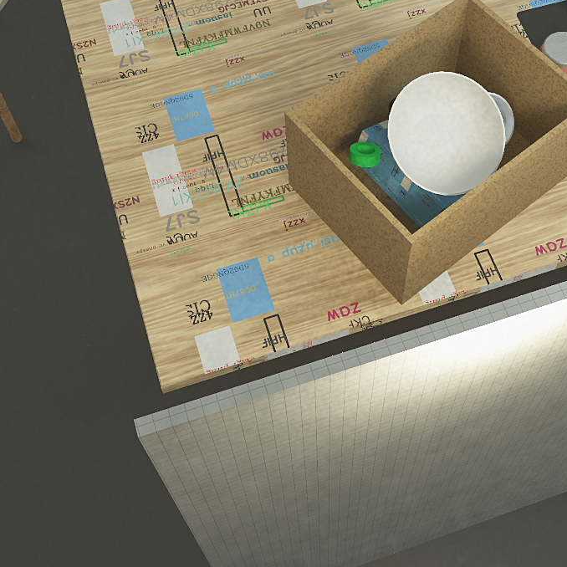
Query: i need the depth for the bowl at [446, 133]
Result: 1.59 metres.
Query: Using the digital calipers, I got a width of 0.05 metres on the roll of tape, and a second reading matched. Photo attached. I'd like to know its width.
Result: 0.05 metres.
